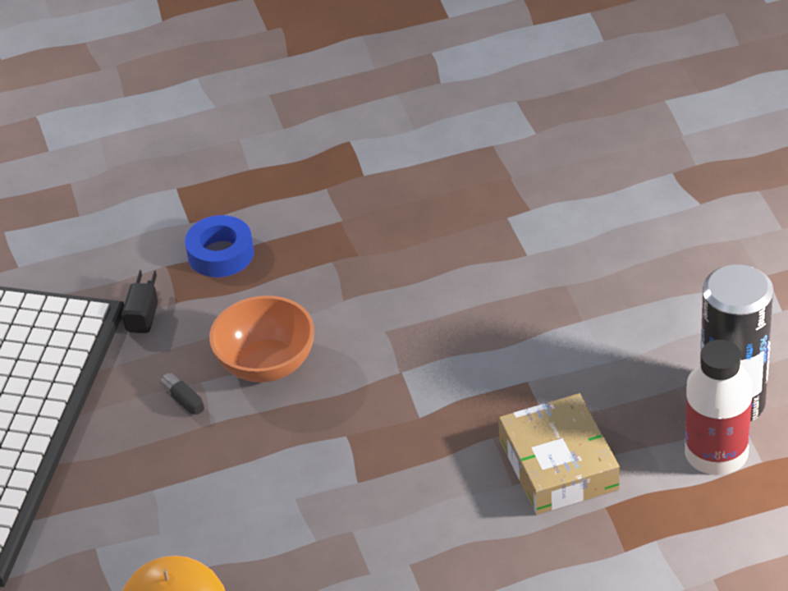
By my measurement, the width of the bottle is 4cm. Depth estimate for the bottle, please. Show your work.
Physical size ~ 4.0 cm, as given
Endpoints: (686, 406), (750, 408)
Apparent size = sqrt((750 - 686)**2 + (408 - 406)**2) = 64 px
Focal length ~ 2360 px
Distance from the camera = focal length * physical size / apparent size = 2360 * 4.0 / 64 = 147.5 cm
